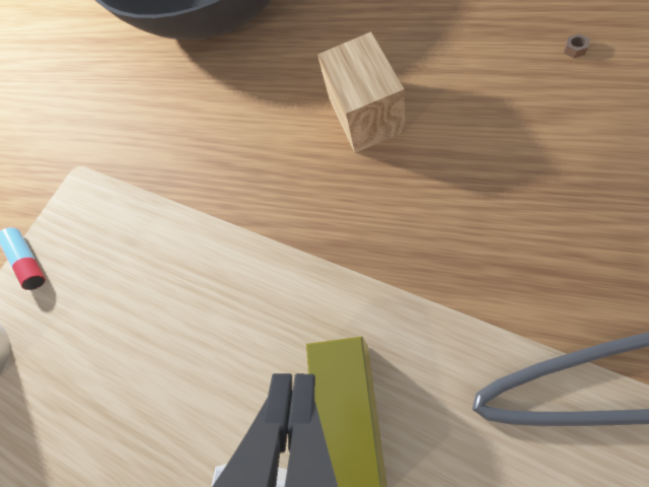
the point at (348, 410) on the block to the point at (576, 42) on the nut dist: 10.9 inches
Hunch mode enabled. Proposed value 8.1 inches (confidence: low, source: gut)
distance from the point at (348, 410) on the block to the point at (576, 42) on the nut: 10.9 inches
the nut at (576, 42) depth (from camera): 11 inches
